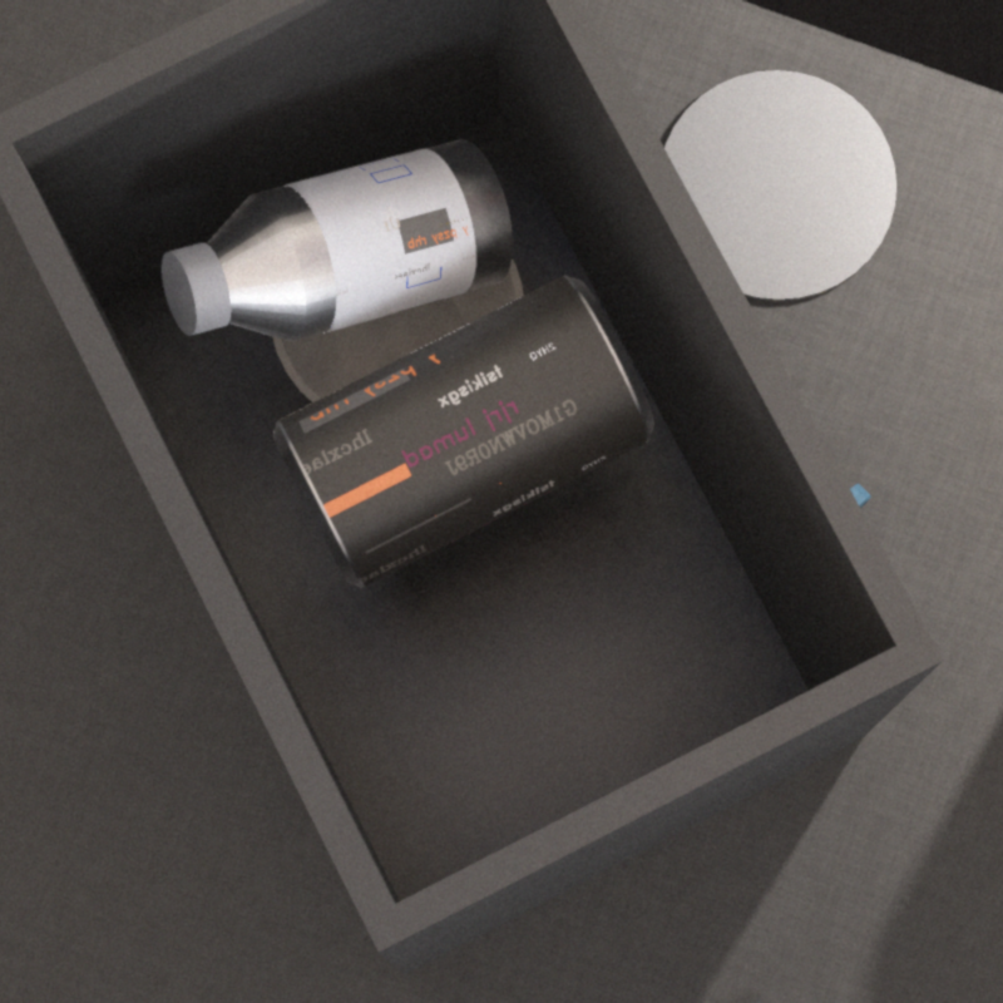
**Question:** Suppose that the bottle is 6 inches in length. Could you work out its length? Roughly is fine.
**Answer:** 6 inches

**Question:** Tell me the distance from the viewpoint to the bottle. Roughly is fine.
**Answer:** 50 inches

